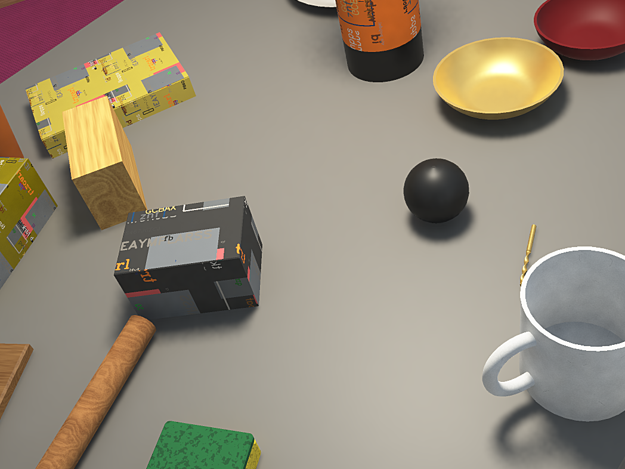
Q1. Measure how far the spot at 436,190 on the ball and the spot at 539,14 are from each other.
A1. About 0.301 m.

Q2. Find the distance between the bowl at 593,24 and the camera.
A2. About 0.803 m.

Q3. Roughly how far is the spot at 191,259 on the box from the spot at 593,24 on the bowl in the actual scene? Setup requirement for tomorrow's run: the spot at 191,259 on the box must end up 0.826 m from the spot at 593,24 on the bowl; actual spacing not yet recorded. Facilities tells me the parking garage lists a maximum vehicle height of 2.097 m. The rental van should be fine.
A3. About 0.521 m.

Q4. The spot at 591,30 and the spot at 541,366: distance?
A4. About 0.466 m.

